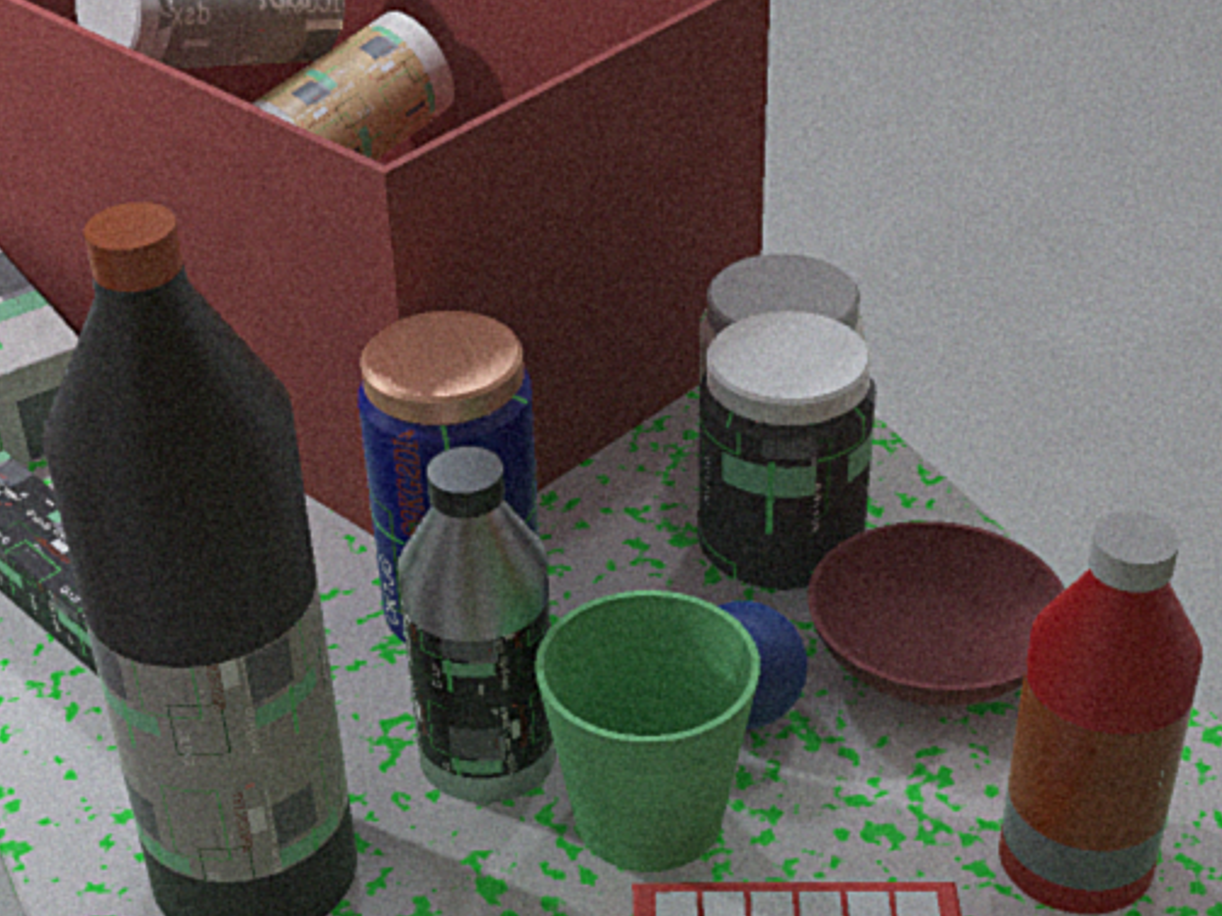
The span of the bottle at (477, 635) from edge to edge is 0.06 metres.
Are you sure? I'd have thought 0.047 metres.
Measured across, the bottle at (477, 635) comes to 0.06 metres.
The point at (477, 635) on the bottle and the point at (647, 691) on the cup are 0.092 metres apart.
